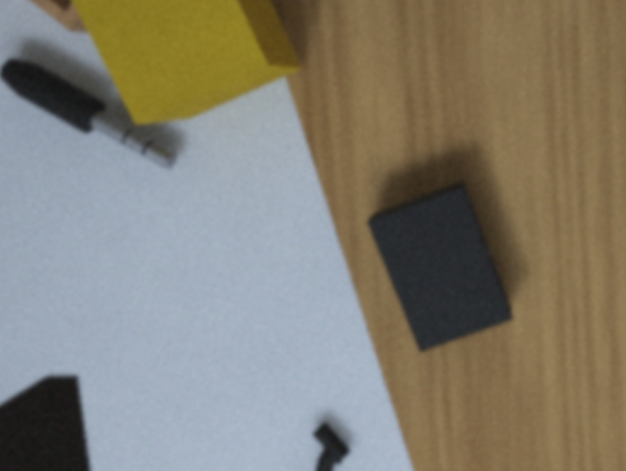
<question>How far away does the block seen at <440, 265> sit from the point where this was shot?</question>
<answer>The distance between the lens and the block seen at <440, 265> is 263 mm.</answer>
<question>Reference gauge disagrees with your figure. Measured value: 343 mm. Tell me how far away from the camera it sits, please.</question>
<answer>Seen from the camera, the block seen at <440, 265> lies at a depth of 343 mm.</answer>
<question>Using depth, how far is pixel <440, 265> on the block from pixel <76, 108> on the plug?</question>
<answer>From pixel <440, 265> on the block to pixel <76, 108> on the plug it is 172 mm.</answer>
